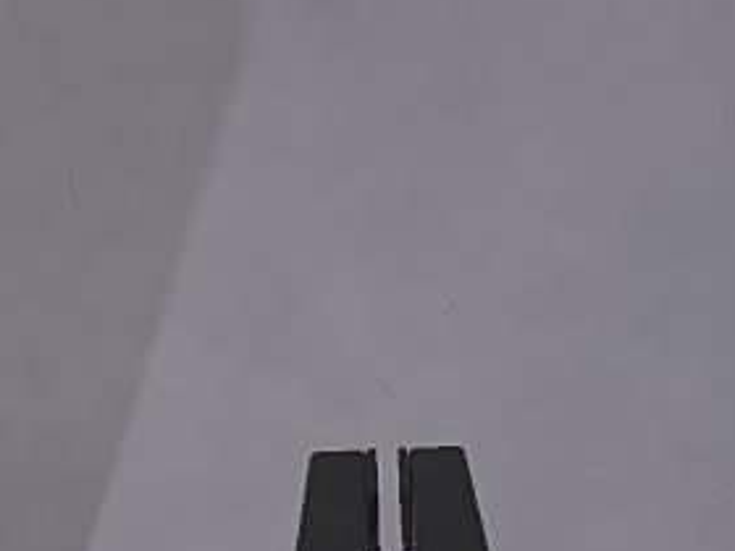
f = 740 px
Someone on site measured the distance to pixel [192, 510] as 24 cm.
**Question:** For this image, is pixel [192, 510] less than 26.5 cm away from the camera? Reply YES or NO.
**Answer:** YES

